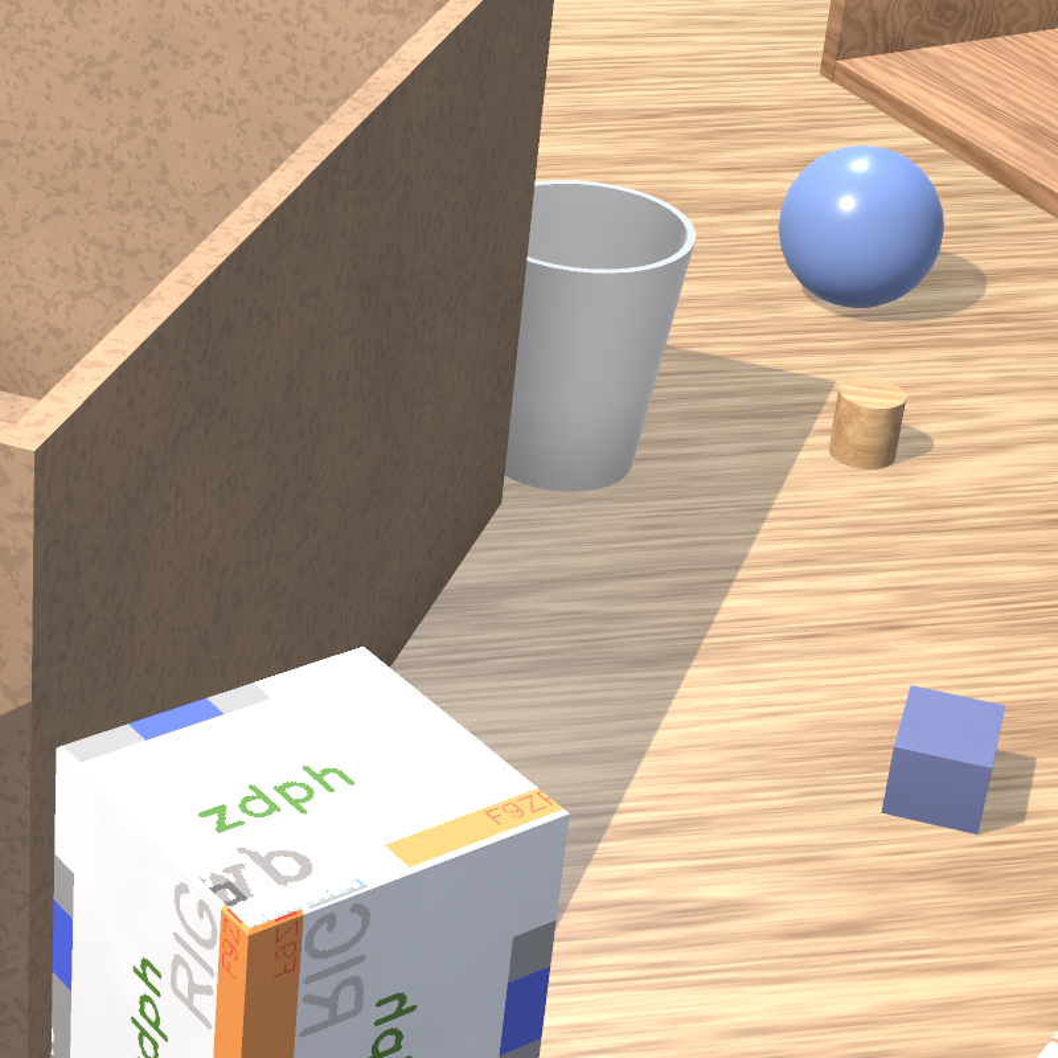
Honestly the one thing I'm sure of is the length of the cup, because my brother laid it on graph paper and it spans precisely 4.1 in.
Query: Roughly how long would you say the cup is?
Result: 4.1 in
